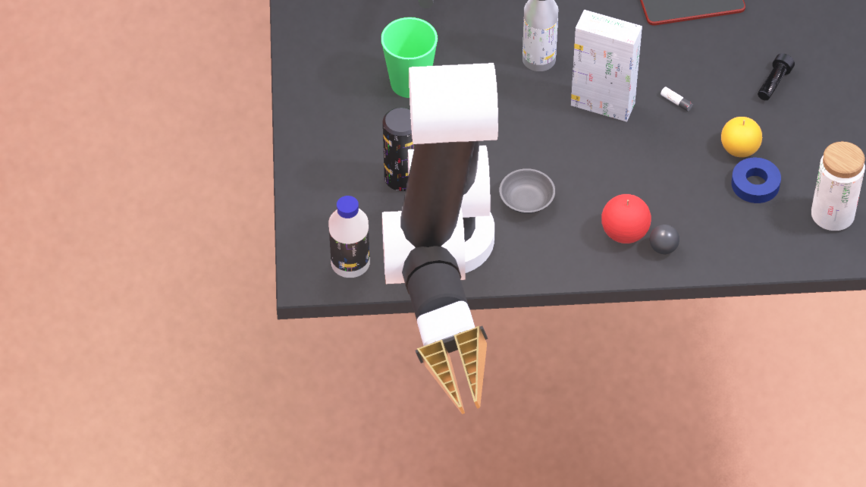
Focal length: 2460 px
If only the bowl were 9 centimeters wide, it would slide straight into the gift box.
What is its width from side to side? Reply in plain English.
Around 8 centimeters, I'd say.
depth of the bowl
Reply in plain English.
The camera is 359 centimeters from the bowl.
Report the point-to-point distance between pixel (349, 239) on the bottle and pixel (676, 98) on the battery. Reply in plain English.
It comes to 59 centimeters.
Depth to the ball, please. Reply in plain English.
Approximately 349 centimeters.
